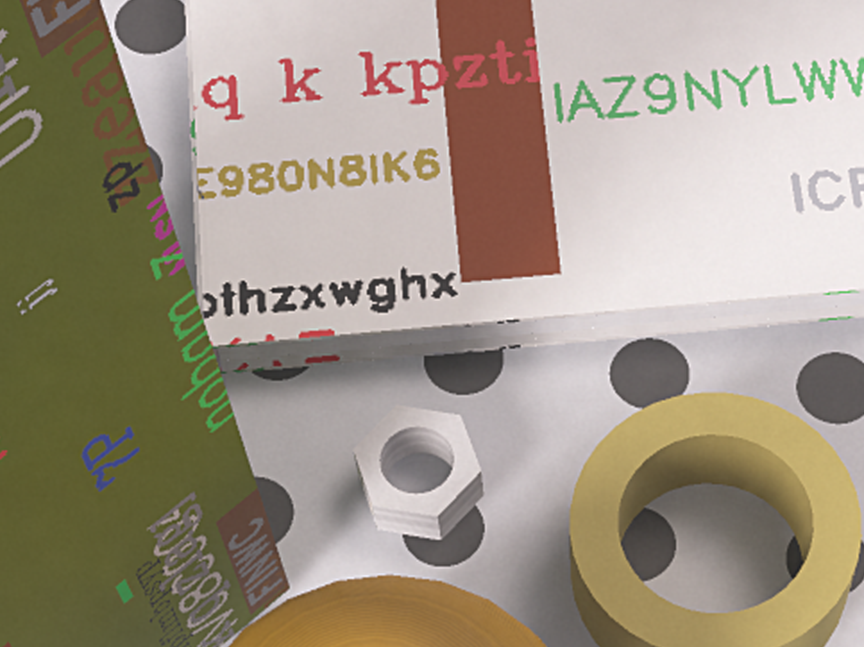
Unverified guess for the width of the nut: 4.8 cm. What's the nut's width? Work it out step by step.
Depth ≈ 38.2 cm
Opposite edges: (366, 491), (472, 453)
Span in pixels = √((472 − 366)² + (491 − 453)²) = 113 px
Focal length ≈ 2260 px
Actual span = depth × span in pixels ÷ focal length = 38.2 × 113 ÷ 2260 = 1.9 cm
